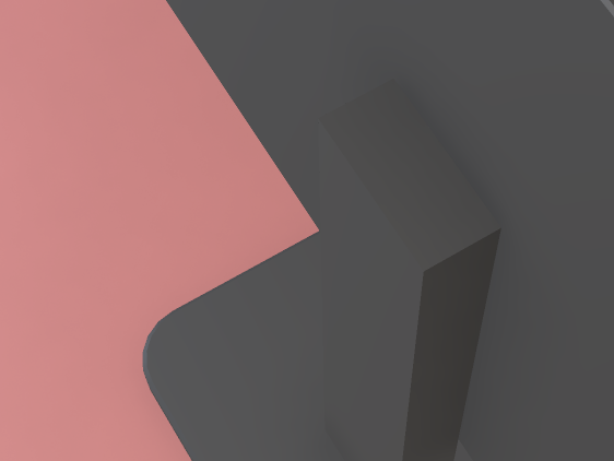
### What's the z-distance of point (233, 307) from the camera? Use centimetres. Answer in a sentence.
Point (233, 307) sits 73.5 centimetres from the camera.

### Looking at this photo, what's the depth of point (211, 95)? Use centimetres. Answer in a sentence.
The camera sees point (211, 95) at a depth of 79.3 centimetres.

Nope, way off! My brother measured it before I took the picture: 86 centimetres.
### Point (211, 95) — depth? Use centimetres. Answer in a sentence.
Seen from the camera, point (211, 95) lies at a depth of 86 centimetres.

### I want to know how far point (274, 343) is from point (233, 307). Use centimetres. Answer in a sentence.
A straight line from point (274, 343) to point (233, 307) would be 2.7 centimetres long.

